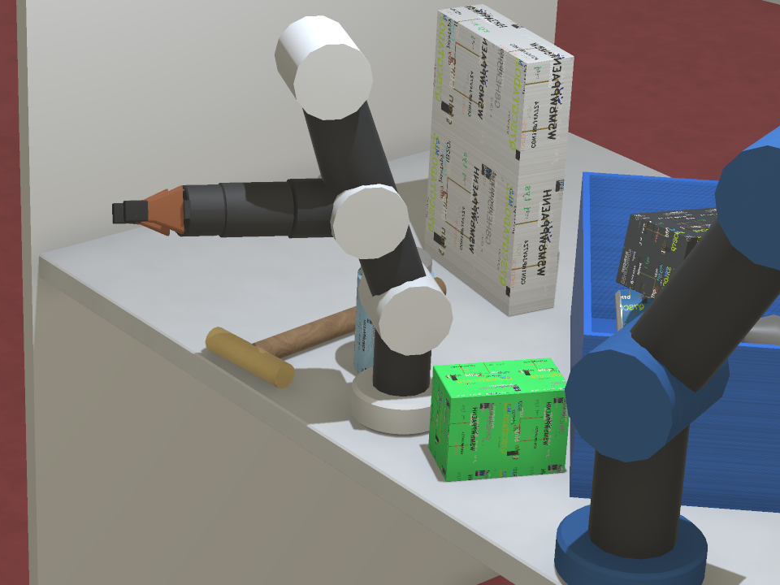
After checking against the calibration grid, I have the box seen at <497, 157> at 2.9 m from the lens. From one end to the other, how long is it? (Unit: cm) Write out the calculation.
Distance from the camera = 290.0 cm (your figure)
Edge pixels: (490, 302), (506, 18)
Size in pixels = sqrt((506 - 490)^2 + (302 - 18)^2) = 284 px
Focal length: about 2380 px
Physical size = distance from the camera * size in pixels / focal length = 290.0 * 284 / 2380 = 34.6 cm
